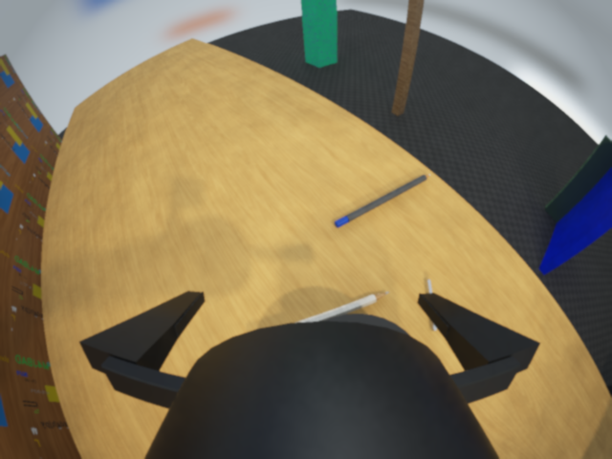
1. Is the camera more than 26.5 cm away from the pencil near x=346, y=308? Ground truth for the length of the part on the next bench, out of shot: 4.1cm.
No
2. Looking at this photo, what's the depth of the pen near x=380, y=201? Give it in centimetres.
26.2
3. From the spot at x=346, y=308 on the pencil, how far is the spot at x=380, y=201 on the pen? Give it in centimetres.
12.2
